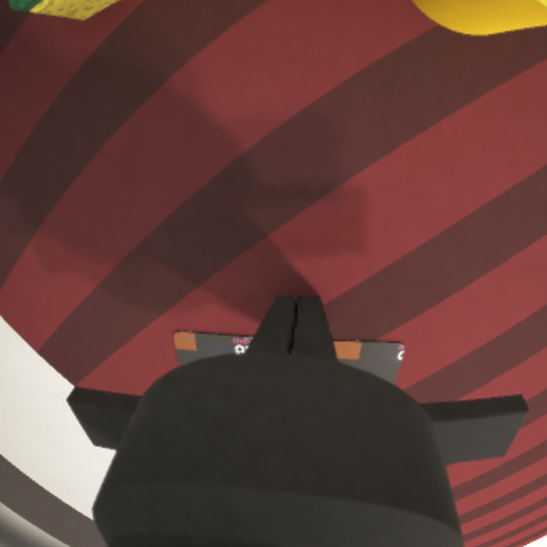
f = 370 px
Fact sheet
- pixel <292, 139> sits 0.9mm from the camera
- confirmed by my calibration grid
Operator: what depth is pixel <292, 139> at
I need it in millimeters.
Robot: That 0.9mm doesn't fit this picture. I'd estimate 98mm.
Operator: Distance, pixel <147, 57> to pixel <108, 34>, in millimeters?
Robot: 16mm
